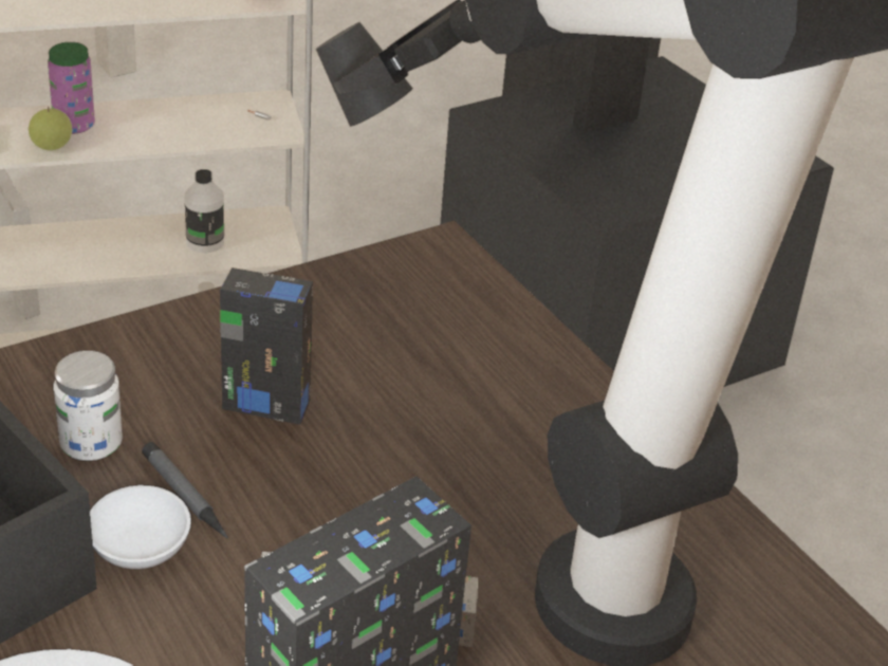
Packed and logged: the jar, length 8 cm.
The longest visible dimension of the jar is 8 cm.
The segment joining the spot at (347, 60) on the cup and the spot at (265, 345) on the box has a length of 23 cm.
